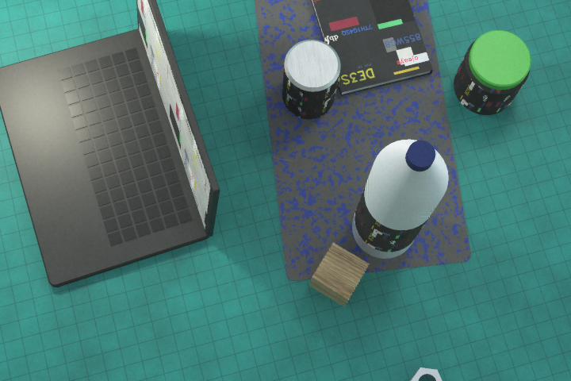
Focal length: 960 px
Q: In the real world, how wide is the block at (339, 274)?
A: 0.05 metres
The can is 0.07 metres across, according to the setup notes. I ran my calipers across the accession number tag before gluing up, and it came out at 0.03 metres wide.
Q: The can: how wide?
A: 0.07 metres
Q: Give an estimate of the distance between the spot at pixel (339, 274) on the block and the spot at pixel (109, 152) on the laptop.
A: 0.35 metres
